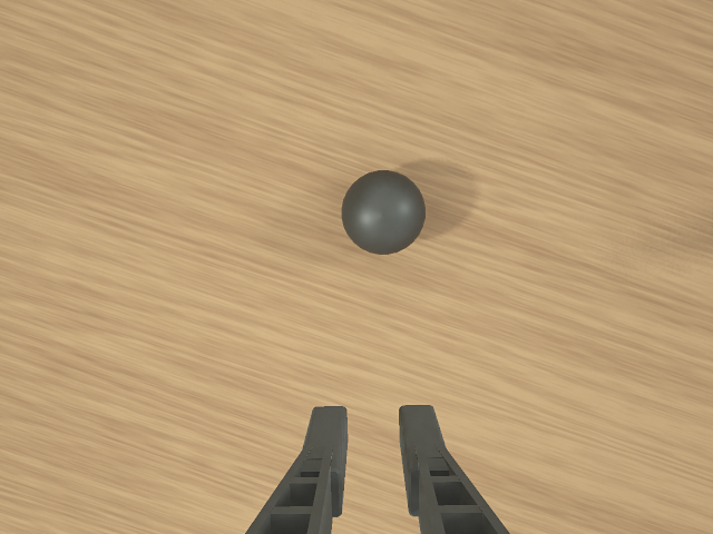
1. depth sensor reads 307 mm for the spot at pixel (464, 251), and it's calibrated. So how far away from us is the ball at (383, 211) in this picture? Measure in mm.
253 mm
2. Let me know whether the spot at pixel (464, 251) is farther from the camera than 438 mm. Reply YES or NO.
NO
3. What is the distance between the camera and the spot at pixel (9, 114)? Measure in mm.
305 mm
